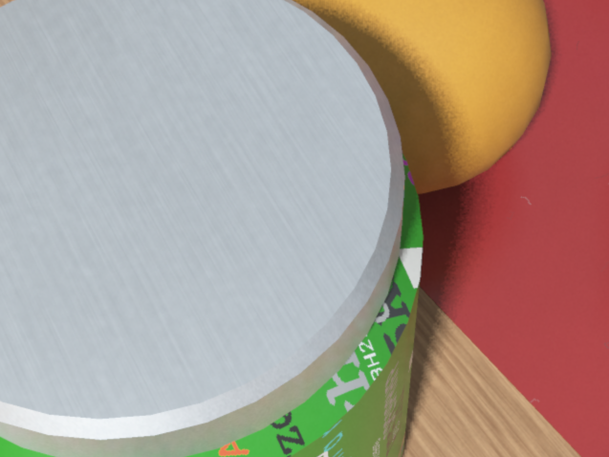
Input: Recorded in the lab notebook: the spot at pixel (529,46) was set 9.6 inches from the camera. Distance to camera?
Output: 9.6 inches
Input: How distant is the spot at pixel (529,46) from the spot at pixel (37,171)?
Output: 4.9 inches
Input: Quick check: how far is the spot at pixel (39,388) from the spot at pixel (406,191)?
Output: 2.6 inches
